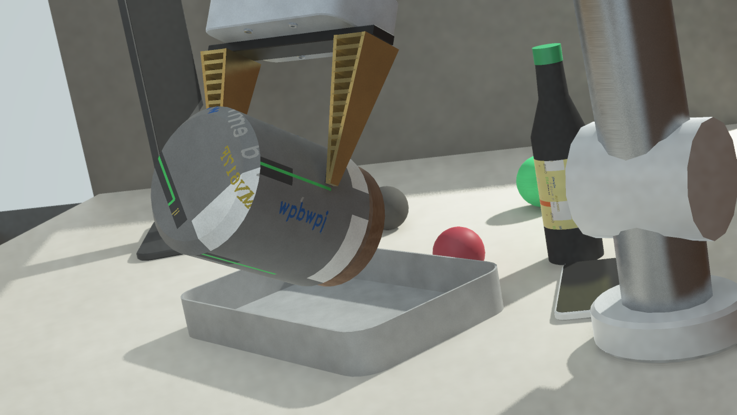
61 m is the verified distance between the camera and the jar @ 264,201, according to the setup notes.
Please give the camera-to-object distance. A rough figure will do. I think there's been a mix-up: it looks like 61cm, not 61 m.
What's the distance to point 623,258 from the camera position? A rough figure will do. Approx. 102cm
